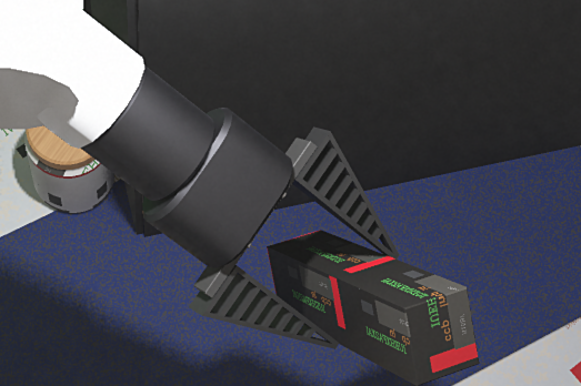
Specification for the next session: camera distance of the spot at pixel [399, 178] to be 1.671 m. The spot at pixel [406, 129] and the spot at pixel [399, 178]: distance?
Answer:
Around 0.116 m, point to point.
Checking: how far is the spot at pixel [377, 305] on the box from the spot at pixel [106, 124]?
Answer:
Around 0.182 m.
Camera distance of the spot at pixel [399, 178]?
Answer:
Close to 1.249 m.
